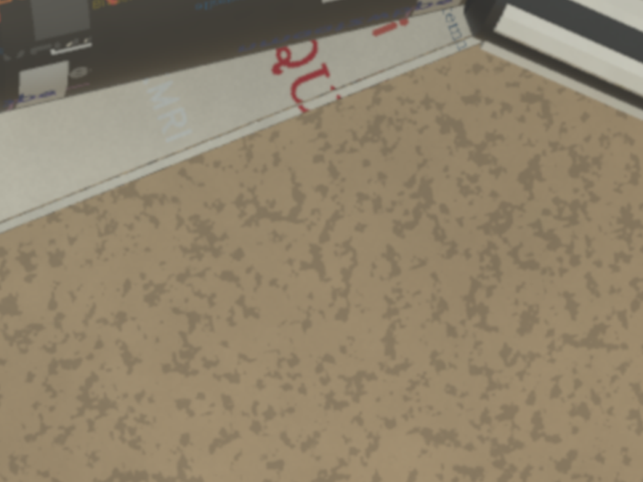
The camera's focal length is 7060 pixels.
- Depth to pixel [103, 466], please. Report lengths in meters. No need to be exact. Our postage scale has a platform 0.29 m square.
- 1.26 m
